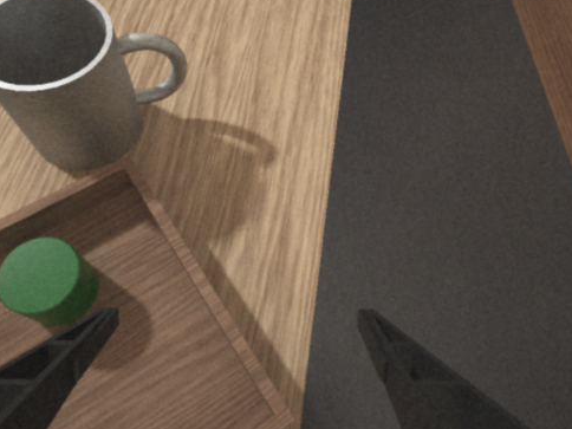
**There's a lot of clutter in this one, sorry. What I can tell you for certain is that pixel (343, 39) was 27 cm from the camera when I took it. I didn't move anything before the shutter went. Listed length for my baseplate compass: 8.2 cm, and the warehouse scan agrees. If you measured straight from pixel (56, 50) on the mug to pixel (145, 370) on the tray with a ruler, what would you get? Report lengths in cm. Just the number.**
15.8

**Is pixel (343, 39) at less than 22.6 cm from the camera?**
No

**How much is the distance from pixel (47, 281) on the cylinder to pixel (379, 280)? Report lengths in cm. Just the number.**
14.1

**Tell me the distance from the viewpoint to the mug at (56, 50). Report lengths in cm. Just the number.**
21.3

